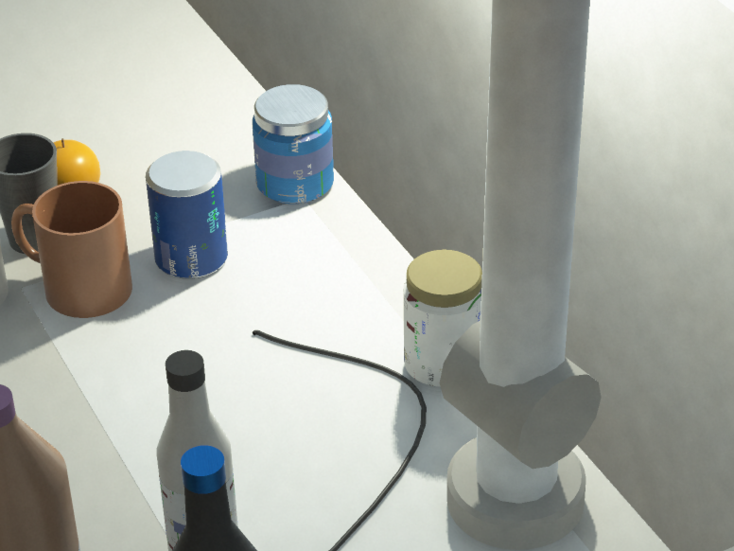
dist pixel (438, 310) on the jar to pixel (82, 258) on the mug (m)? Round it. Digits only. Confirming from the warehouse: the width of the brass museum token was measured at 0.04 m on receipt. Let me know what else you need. 0.4
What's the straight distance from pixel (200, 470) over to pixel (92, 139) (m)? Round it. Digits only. 0.9
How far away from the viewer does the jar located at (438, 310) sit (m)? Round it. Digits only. 1.8
